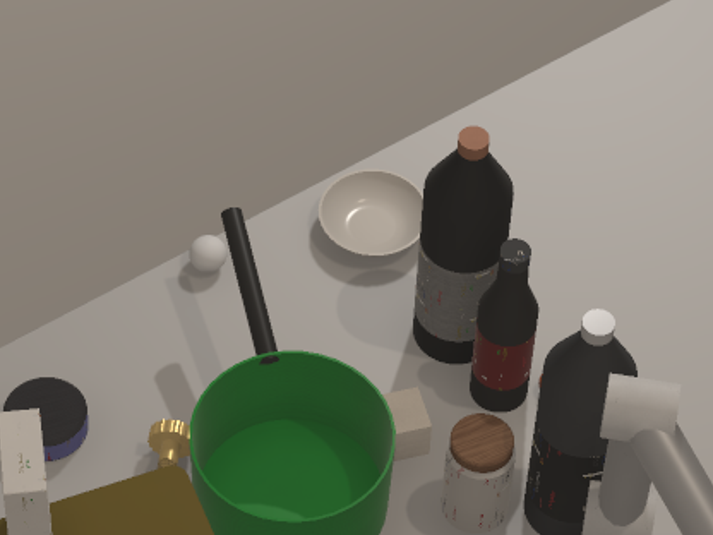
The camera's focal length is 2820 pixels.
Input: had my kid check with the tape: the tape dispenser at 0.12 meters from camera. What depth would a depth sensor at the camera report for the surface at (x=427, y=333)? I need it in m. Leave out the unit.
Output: 2.9
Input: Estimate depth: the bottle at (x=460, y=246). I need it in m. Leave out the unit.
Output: 2.76
